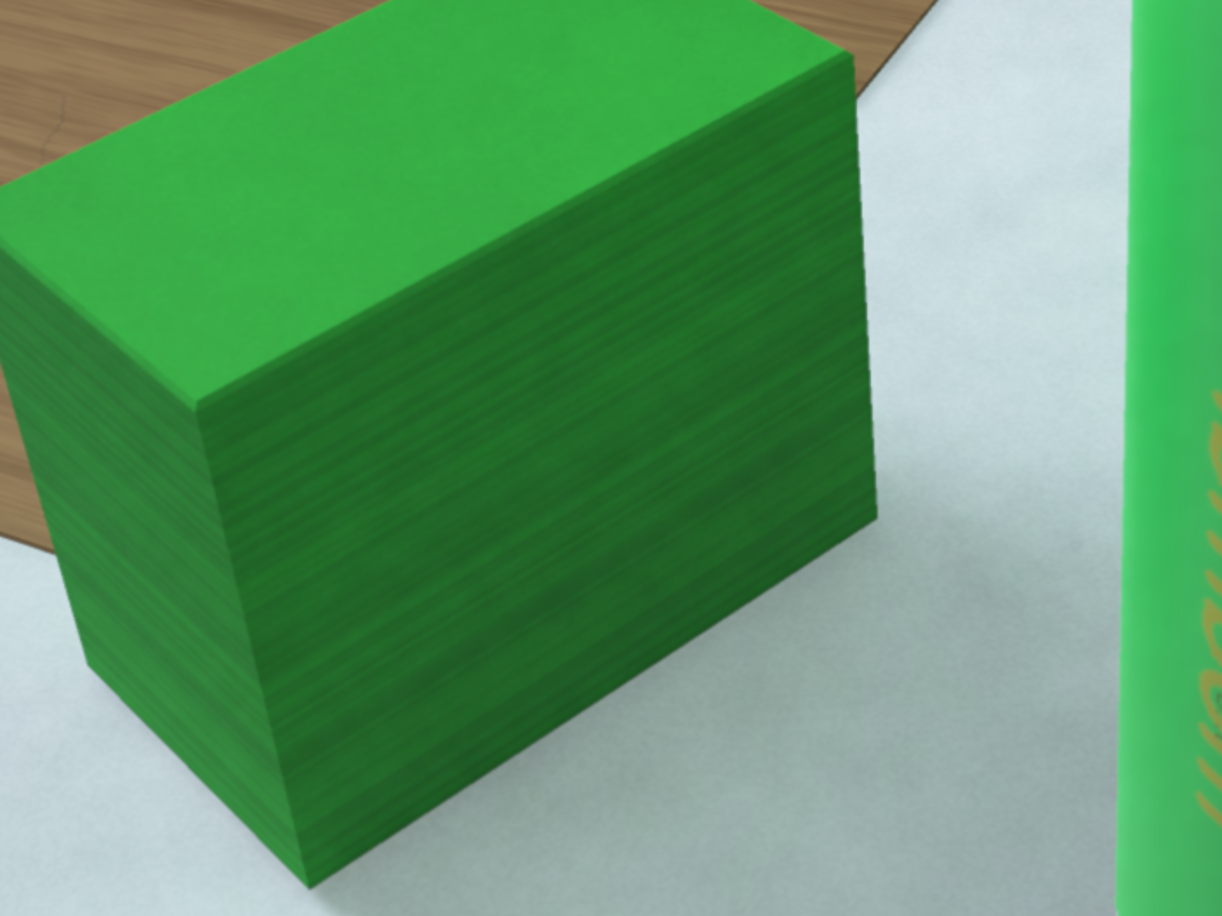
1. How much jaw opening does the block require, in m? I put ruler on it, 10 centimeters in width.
0.1 m
